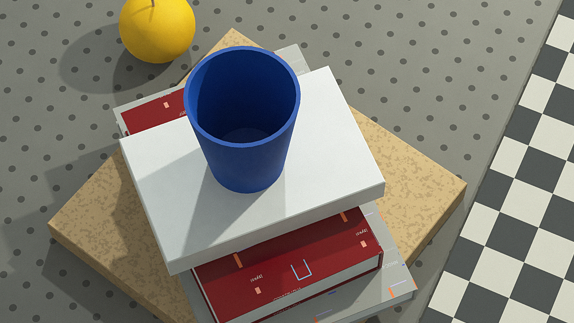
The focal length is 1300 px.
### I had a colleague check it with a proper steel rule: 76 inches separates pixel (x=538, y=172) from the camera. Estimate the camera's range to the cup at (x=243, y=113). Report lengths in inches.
38.4 inches

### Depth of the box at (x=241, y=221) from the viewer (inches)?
37.8 inches

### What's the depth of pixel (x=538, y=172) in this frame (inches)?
76 inches

